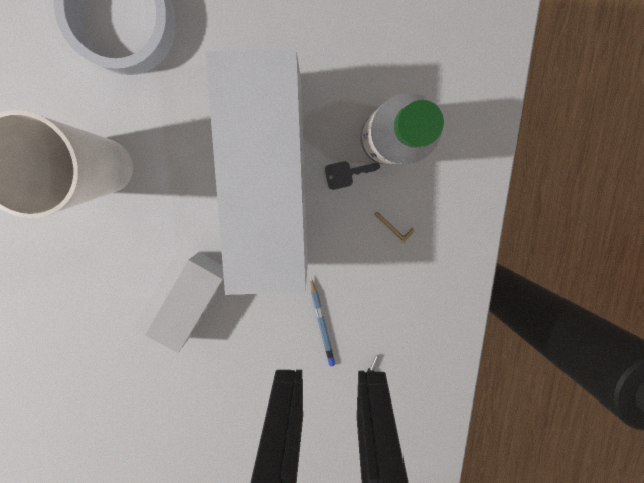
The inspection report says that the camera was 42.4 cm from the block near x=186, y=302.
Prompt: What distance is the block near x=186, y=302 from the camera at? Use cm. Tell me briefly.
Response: The camera depth at the block near x=186, y=302 is 42.4 cm.

